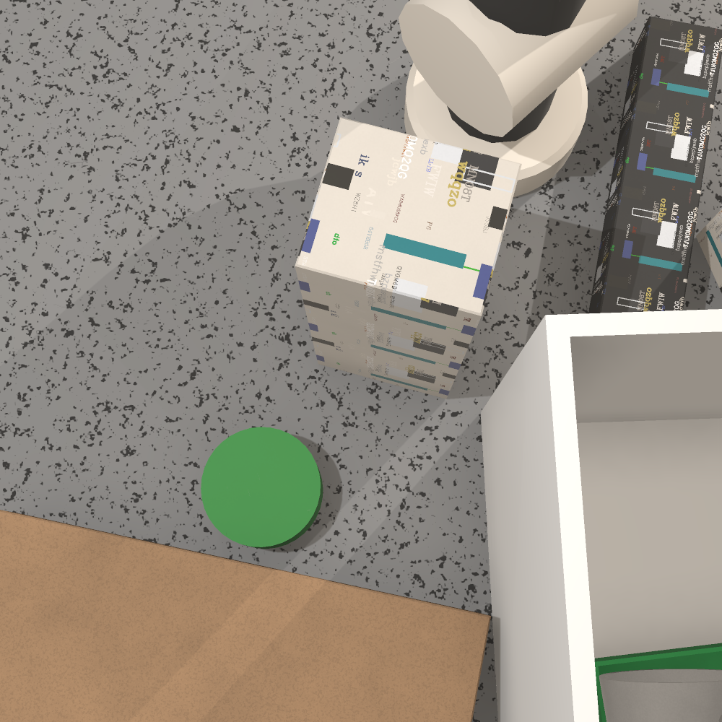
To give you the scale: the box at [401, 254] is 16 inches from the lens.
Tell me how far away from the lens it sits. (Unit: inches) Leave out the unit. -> 16
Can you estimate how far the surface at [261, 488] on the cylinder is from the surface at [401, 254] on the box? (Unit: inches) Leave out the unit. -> 7.5
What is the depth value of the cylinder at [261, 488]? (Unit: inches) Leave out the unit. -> 21.6
